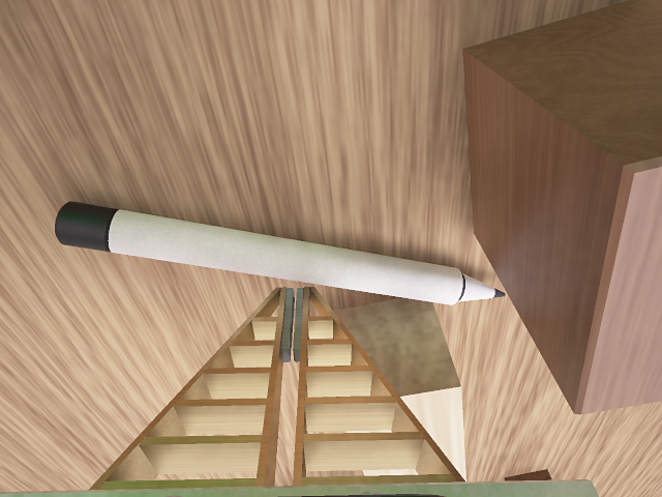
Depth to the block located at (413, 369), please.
125 millimetres
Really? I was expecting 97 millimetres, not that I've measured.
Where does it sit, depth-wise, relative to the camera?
125 millimetres
